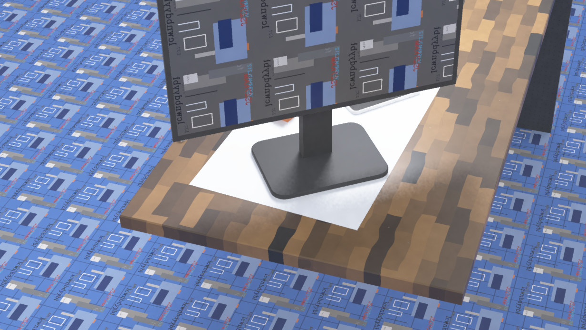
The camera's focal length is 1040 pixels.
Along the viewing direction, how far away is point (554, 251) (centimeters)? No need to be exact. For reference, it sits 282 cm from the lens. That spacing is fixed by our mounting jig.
282 cm
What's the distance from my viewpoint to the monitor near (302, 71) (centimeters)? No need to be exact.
approximately 176 cm
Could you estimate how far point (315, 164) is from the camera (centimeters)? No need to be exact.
approximately 187 cm
